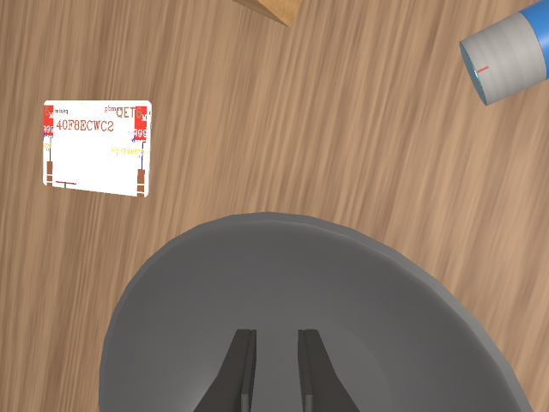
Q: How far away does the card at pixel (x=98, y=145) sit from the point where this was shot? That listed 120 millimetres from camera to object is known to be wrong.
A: The depth is 251 millimetres.
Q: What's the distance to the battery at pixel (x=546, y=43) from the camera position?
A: Approximately 135 millimetres.
